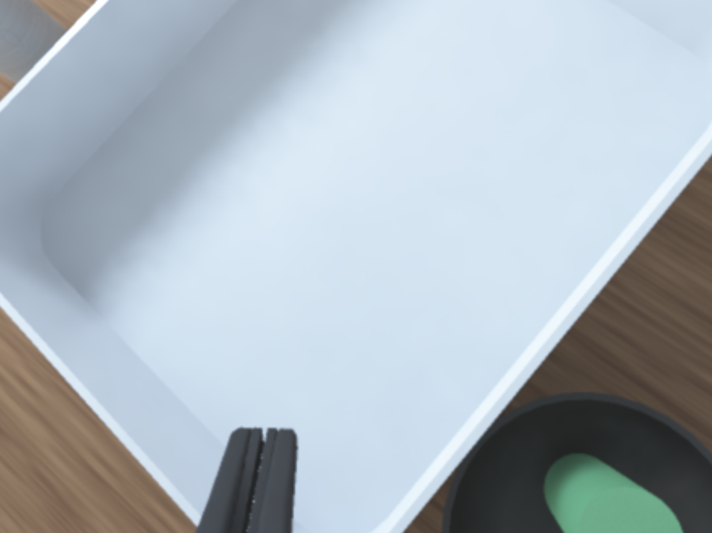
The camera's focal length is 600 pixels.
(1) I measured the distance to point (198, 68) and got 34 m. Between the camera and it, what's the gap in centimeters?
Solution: About 34 cm, going by the photo. Is 34 m a typo?
